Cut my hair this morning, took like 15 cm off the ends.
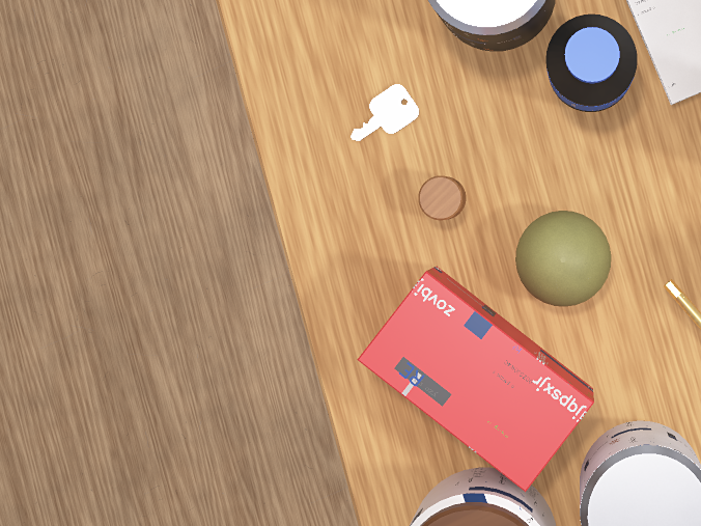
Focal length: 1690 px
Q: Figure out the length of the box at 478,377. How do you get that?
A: Depth ~ 94.9 cm
Edge pixels: (394, 311), (562, 442)
Apparent size = sqrt((562 - 394)**2 + (442 - 311)**2) = 213 px
True size = depth * apparent size / focal length = 94.9 * 213 / 1690 = 12.0 cm
